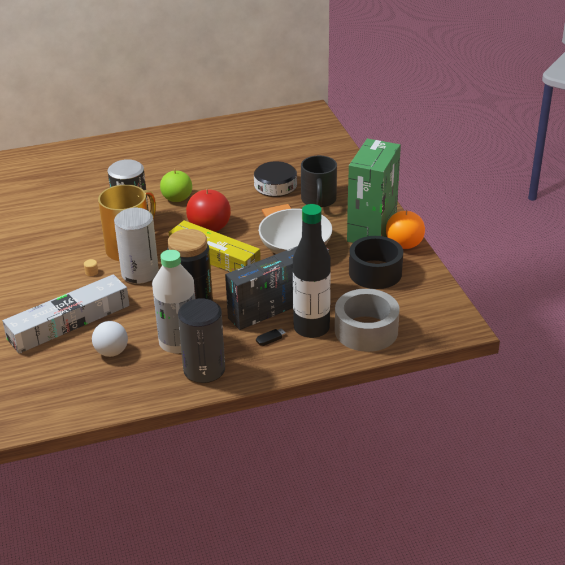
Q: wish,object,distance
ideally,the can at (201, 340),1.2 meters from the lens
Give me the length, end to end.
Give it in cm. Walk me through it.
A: Distance ≈ 163.1 cm
Endpoints: (198, 299), (204, 382)
Apparent size = sqrt((204 - 198)^2 + (382 - 299)^2) = 83 px
Focal length ≈ 1060 px
Real size = distance * apparent size / focal length = 163.1 * 83 / 1060 = 12.8 cm
